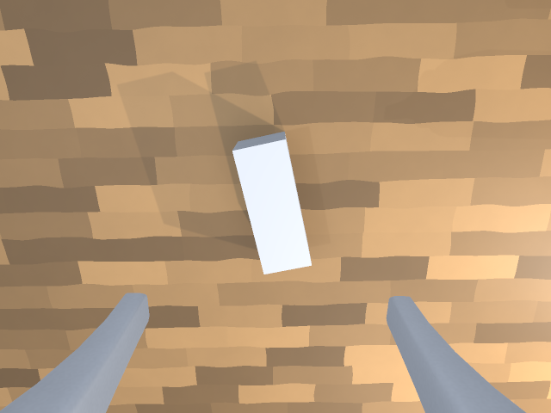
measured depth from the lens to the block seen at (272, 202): 13.6 in.
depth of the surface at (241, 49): 13.7 in.
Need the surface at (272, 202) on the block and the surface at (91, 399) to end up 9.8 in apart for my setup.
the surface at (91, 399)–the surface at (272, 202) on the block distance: 10.7 in.
